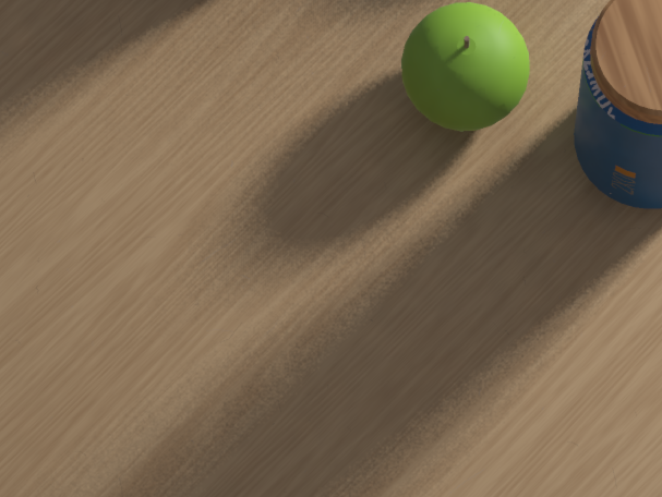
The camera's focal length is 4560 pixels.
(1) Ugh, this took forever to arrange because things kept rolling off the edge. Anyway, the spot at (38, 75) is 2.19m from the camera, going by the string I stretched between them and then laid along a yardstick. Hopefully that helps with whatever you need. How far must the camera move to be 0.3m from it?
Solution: 1.89m
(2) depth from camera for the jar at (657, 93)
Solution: Around 2.04m
